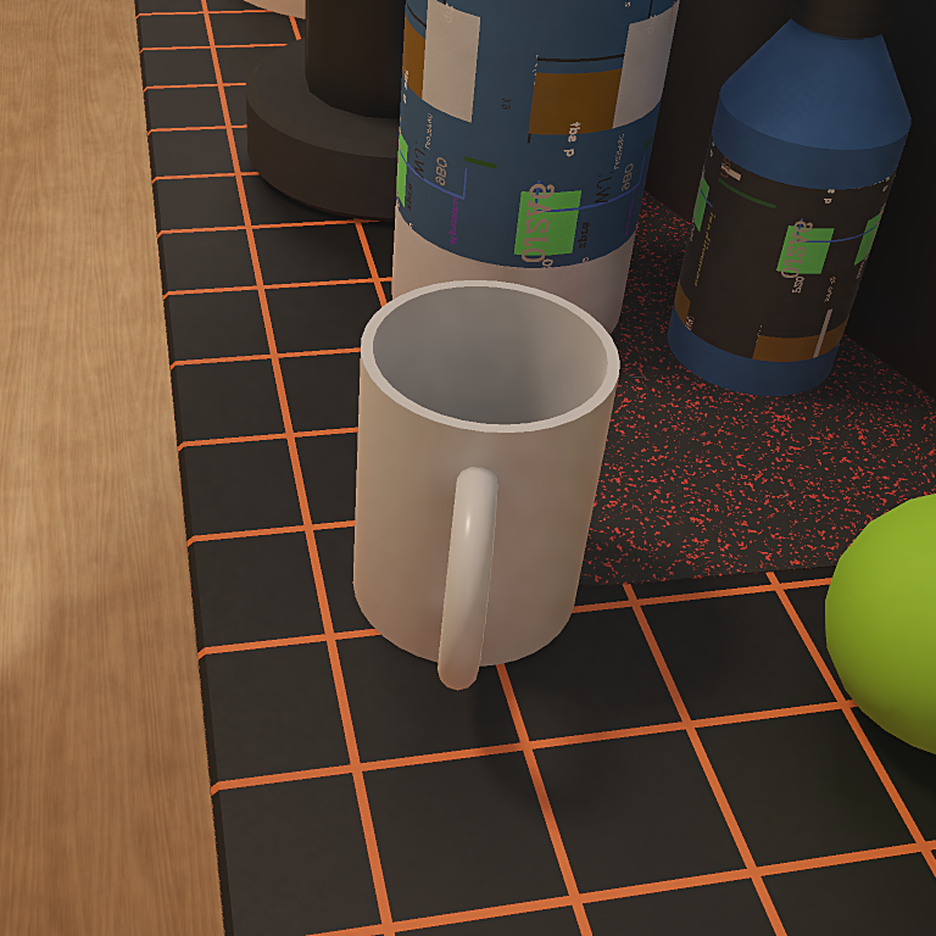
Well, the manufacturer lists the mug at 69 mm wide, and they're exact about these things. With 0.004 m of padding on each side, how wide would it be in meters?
It works out to 0.077 m.

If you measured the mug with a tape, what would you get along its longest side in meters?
It's 0.116 m long.

